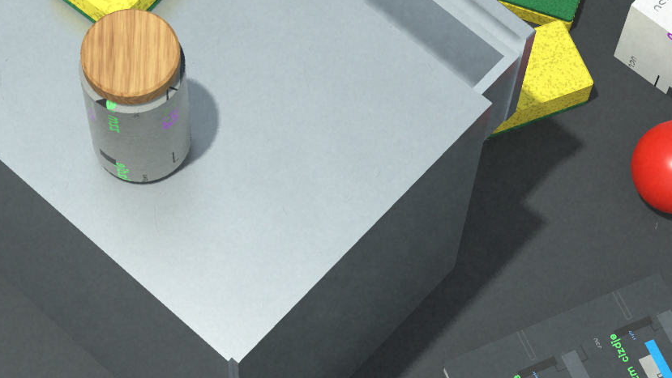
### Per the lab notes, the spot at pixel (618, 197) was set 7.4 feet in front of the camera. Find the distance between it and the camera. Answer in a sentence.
Seen from the camera, the spot at pixel (618, 197) lies at a depth of 7.4 feet.

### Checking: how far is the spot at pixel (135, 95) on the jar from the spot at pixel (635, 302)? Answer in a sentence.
The Euclidean distance from the spot at pixel (135, 95) on the jar to the spot at pixel (635, 302) measures 2.5 feet.

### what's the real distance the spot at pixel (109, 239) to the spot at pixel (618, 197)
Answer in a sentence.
Going straight from the spot at pixel (109, 239) to the spot at pixel (618, 197) covers 2.3 feet.

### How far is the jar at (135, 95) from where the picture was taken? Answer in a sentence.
The distance between the lens and the jar at (135, 95) is 5.4 feet.

